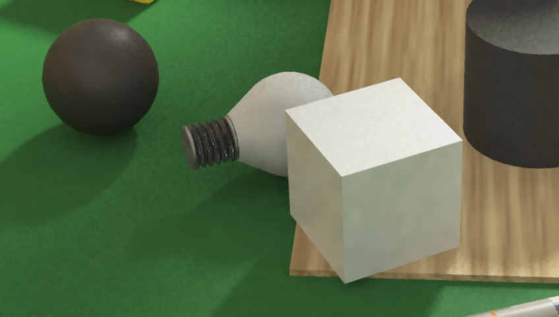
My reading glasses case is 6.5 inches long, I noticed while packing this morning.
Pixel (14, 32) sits 26.6 inches from the camera.
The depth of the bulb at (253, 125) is 21.7 inches.
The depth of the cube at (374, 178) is 19.7 inches.
